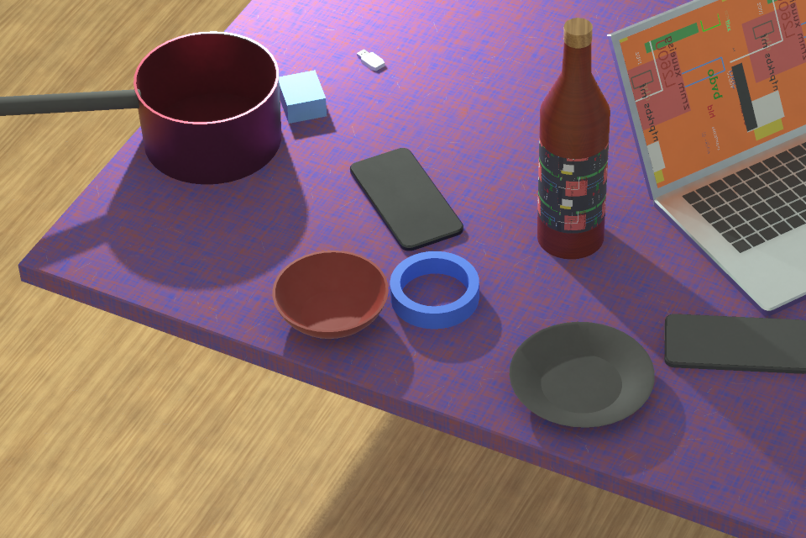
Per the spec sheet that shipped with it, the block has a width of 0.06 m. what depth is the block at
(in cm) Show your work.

True size = 6.0 cm (as stated)
Edges: (280, 100), (323, 92)
Apparent size = √((323 - 280)² + (100 - 92)²) = 44 px
Focal length ≈ 2320 px
Distance from the camera = focal length × true size / apparent size = 2320 × 6.0 / 44 = 316.4 cm
